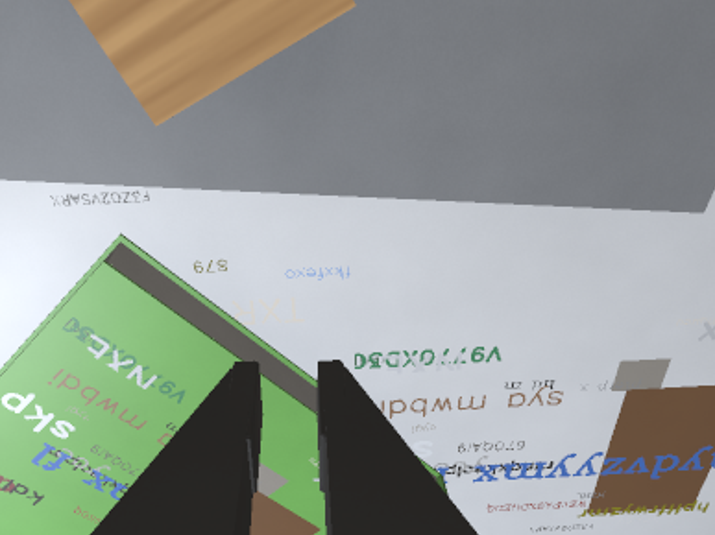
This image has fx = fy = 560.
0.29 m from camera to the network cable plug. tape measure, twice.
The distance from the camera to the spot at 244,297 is 0.19 m.
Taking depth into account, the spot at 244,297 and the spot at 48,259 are 0.064 m apart.
